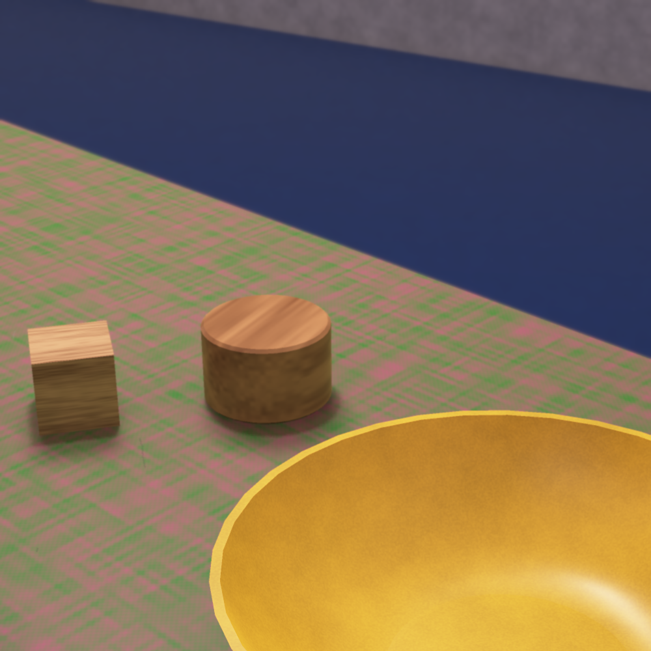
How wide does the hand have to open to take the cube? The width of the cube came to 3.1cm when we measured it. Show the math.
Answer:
Physical size ≈ 3.1 cm (from the question)
There's nothing to calculate: the width is 3.1 cm.
